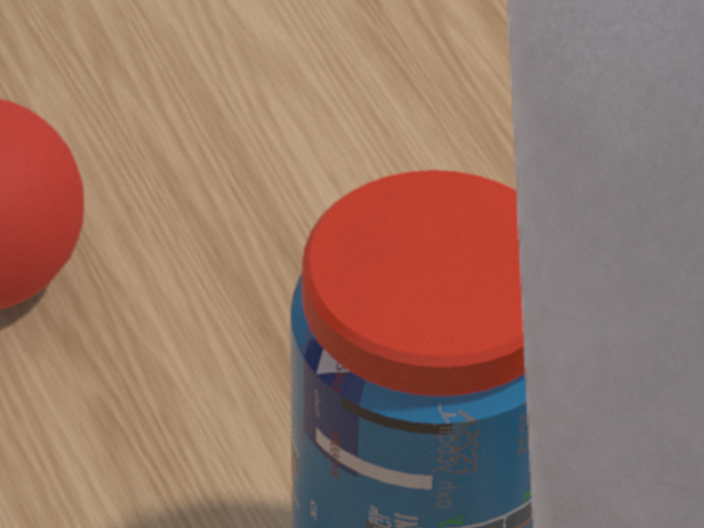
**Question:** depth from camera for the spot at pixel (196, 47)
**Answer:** Maybe 42.3 inches.

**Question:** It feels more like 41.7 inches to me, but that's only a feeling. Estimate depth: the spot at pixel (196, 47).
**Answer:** Around 42.3 inches.

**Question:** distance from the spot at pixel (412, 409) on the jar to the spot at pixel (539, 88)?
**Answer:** Close to 17.2 inches.

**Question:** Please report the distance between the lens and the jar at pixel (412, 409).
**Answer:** 30.8 inches from the camera.

